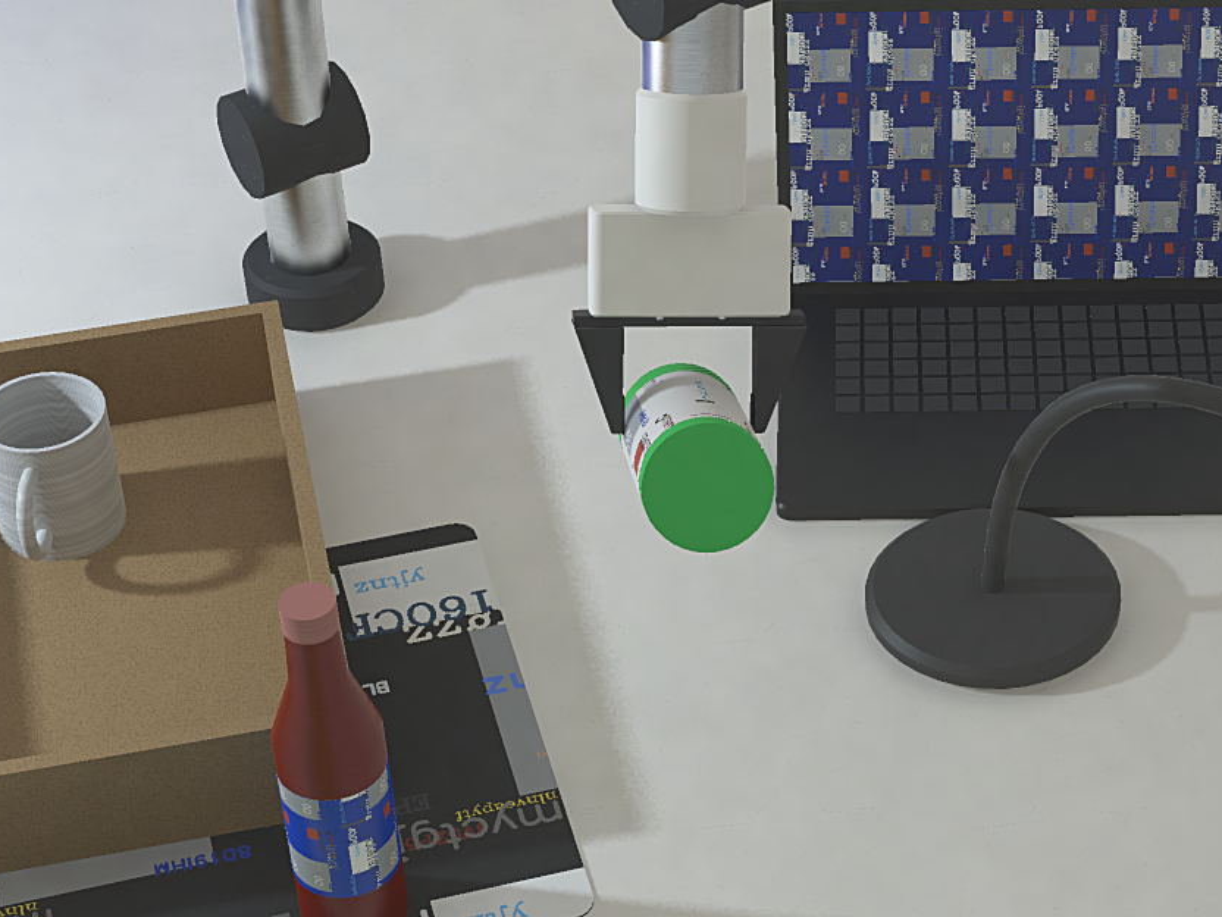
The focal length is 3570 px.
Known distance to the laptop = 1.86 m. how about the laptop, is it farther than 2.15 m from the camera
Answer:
nope
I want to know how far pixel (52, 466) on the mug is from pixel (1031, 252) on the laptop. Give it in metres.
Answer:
0.51 m
